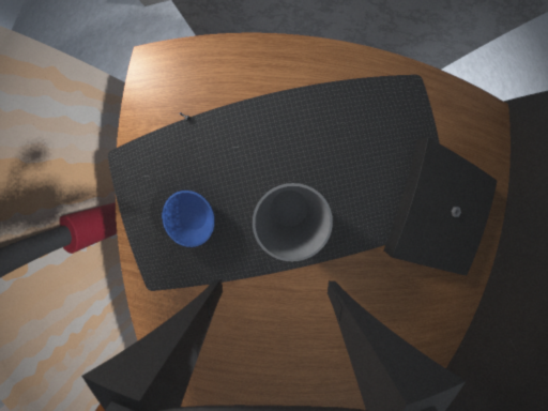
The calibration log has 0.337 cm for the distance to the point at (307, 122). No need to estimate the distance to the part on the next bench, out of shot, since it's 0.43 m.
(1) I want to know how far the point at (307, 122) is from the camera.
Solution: That 0.337 cm doesn't fit this picture. I'd estimate 0.337 m.
